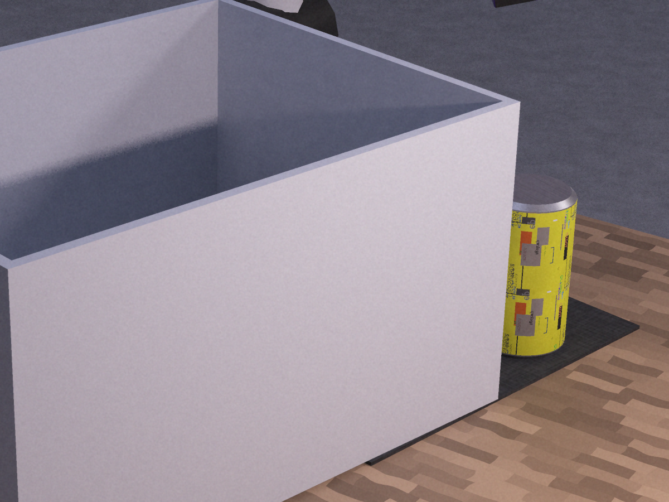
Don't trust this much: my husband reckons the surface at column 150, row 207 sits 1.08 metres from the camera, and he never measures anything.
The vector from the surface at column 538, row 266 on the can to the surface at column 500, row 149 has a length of 0.14 metres.
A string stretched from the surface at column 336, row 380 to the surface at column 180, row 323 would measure 0.15 metres.
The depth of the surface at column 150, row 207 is 1.431 metres.
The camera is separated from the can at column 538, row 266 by 1.34 metres.
